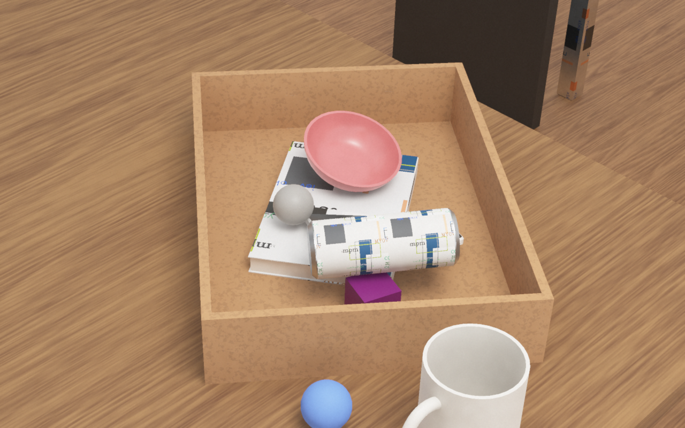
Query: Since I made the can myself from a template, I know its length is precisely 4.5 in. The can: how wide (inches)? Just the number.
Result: 1.7
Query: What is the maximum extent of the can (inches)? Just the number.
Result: 4.5
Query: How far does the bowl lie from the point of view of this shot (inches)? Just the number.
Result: 42.1
